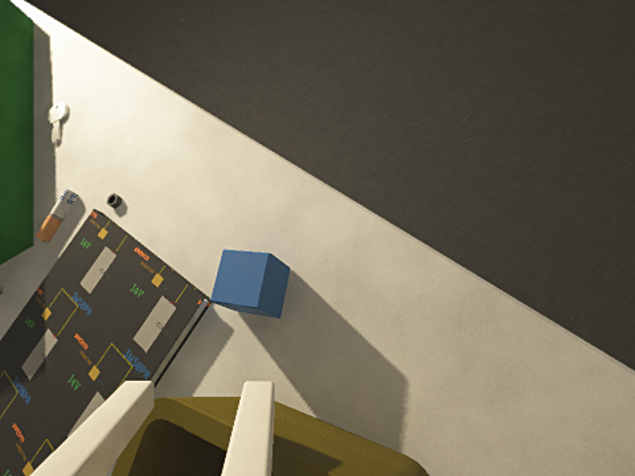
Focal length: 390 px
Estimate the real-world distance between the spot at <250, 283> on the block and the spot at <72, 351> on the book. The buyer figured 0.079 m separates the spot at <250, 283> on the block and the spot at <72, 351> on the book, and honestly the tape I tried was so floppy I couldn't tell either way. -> About 0.14 m.
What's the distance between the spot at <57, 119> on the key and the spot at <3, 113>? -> About 0.045 m.
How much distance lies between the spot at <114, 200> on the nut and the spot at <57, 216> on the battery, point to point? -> About 0.051 m.
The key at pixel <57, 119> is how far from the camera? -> About 0.341 m.
